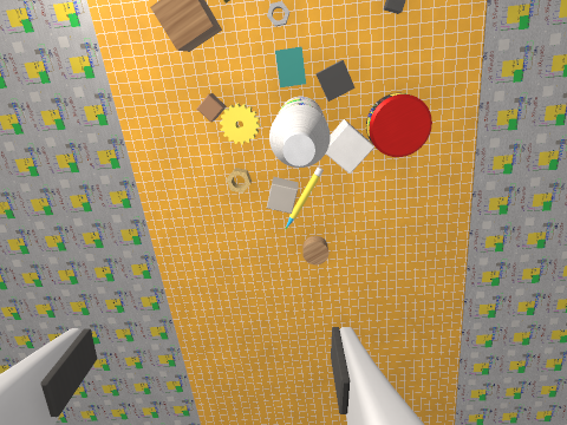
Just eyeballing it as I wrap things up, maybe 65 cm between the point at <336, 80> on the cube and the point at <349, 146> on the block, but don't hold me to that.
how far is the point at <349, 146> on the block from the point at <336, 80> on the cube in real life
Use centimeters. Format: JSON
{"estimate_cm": 8.7}
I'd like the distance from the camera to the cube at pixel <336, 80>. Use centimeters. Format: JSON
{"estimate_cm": 47.8}
